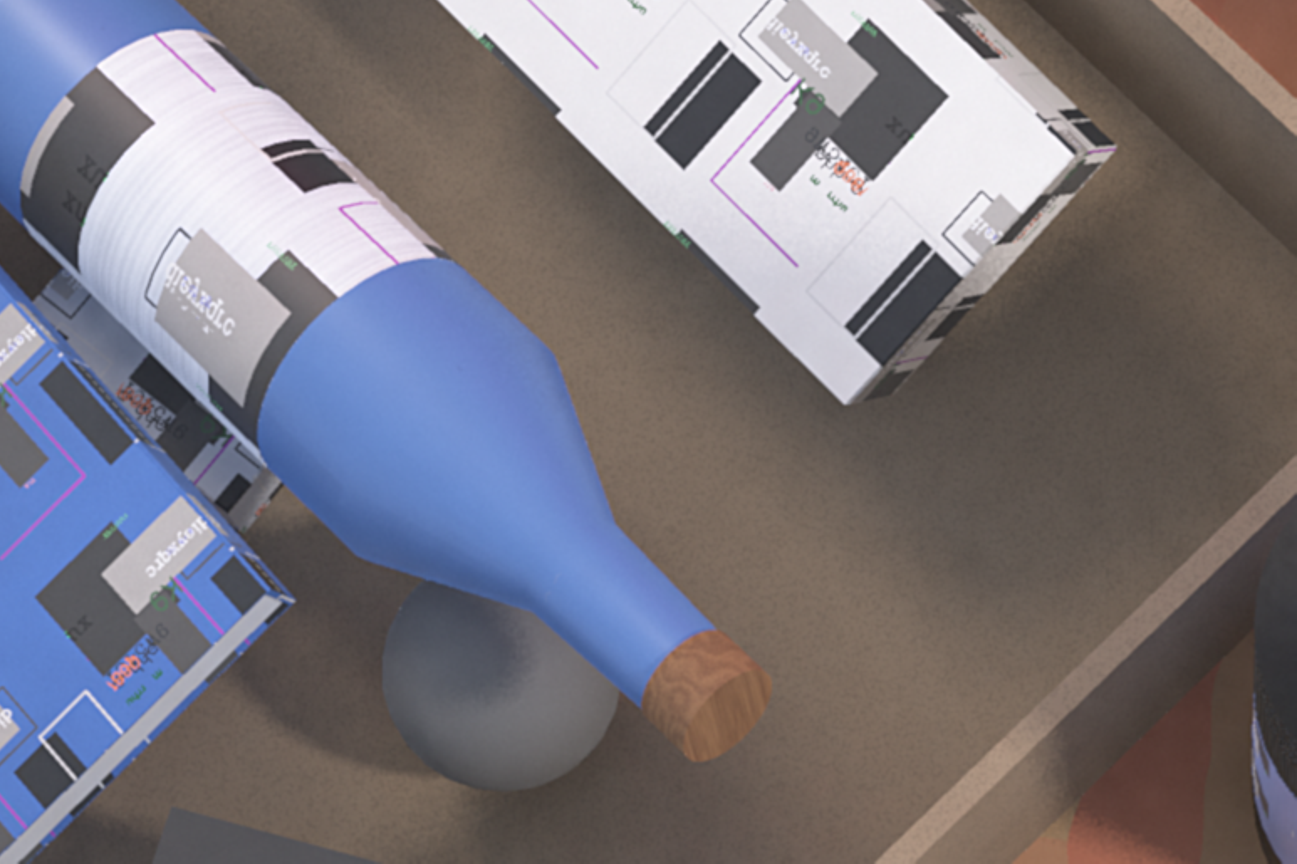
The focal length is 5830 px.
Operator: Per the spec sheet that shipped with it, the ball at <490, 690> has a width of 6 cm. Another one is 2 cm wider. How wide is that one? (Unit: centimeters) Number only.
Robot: 8
